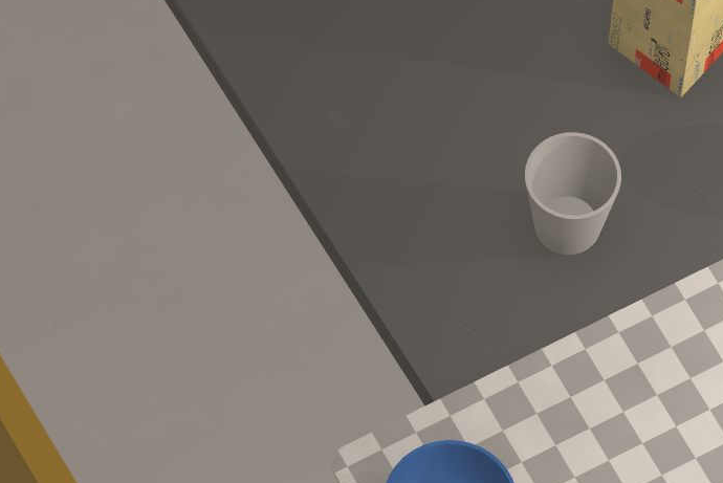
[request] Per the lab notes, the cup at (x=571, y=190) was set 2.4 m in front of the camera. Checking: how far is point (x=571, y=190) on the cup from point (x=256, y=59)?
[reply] 0.21 m
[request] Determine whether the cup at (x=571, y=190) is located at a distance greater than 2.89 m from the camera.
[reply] no
